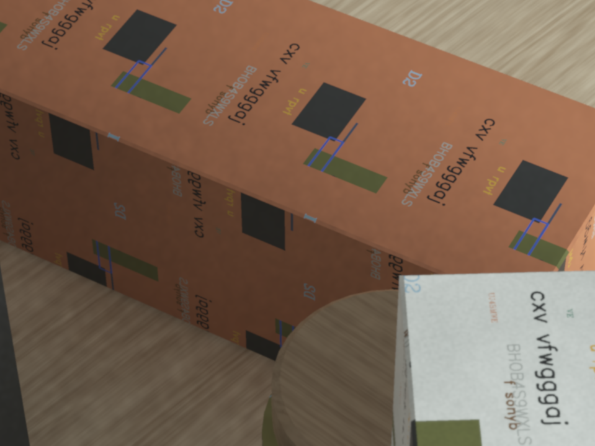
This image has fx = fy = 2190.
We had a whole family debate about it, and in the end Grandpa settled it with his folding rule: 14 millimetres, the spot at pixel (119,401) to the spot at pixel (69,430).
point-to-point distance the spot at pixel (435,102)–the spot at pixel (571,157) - 34 millimetres
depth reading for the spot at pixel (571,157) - 485 millimetres
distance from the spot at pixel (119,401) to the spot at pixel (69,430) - 14 millimetres
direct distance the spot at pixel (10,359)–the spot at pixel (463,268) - 104 millimetres
